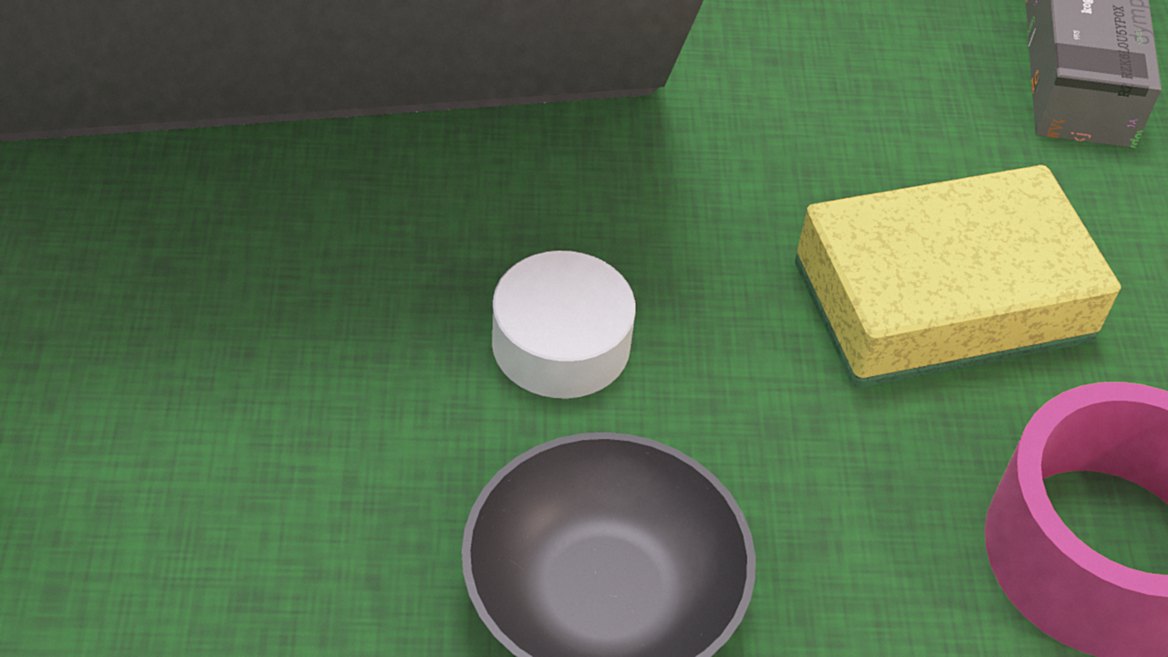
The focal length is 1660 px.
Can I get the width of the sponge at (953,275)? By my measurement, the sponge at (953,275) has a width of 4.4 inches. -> 4.4 inches.
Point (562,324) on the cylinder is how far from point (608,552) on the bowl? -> Approximately 5.3 inches.
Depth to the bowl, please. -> Approximately 34.4 inches.
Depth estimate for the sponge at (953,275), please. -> Approximately 37.4 inches.
